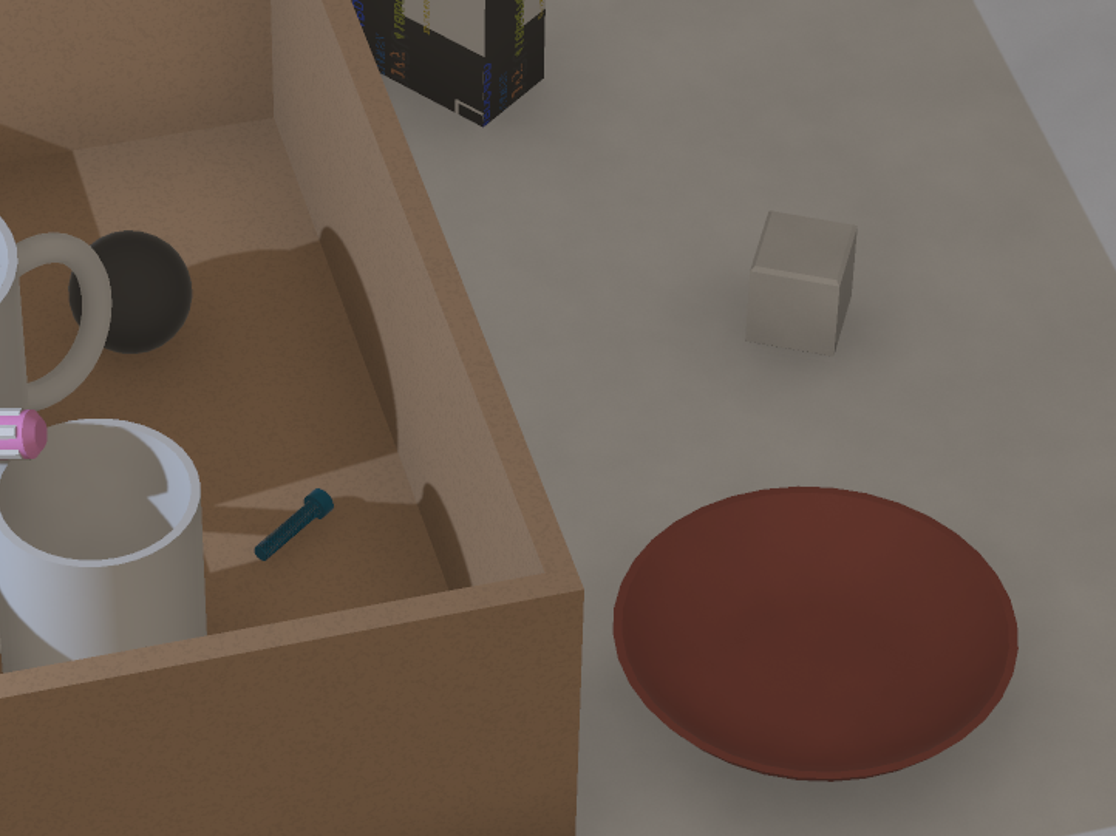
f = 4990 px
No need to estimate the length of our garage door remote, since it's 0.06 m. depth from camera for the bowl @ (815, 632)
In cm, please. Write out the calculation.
True span ≈ 13.1 cm
Edges: (614, 634), (1016, 634)
Span in the image = 1016 − 614 = 402 px
Distance from the camera = focal length × true span ÷ span in the image = 4990 × 13.1 ÷ 402 = 162.6 cm
